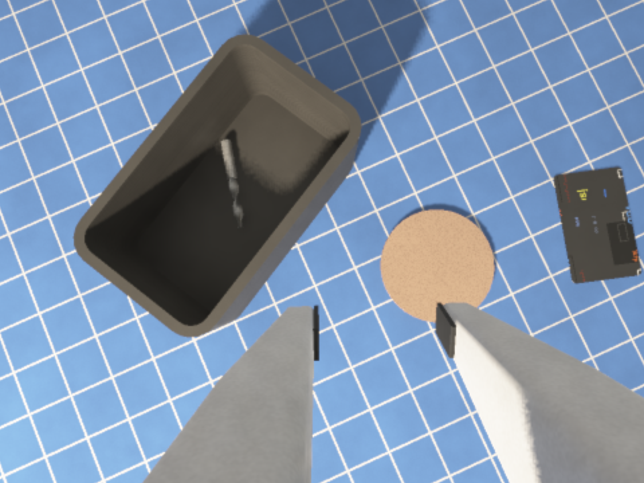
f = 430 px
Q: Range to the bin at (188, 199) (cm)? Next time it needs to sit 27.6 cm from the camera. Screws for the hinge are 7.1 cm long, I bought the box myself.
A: 33.3 cm.
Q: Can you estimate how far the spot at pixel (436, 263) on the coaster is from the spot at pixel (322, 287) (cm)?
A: 9 cm.
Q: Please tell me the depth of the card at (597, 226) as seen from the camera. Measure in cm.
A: 33.1 cm.
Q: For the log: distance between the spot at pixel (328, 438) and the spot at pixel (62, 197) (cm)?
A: 27.9 cm.
